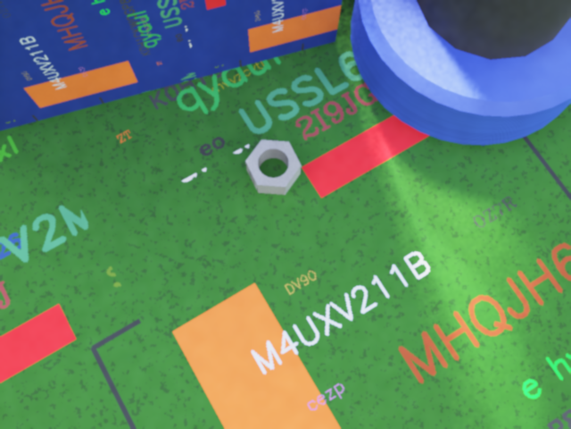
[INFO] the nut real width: 0.8 in
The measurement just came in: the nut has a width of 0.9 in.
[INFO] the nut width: 0.9 in
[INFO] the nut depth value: 10.4 in
